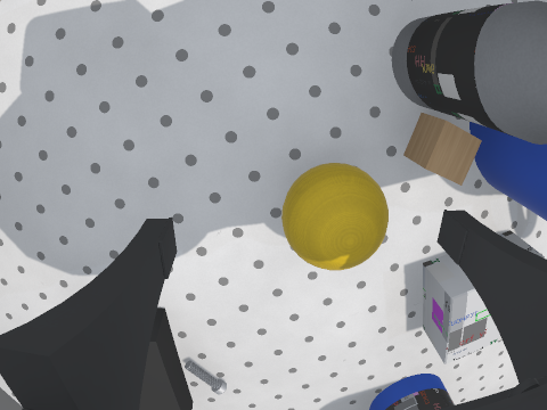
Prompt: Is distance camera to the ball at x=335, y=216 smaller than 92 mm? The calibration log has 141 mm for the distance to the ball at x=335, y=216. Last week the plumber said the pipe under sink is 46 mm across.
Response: no

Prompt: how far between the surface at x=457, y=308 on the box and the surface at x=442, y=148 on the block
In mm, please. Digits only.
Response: 92

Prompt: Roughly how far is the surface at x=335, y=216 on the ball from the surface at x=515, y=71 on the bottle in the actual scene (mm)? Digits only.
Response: 87

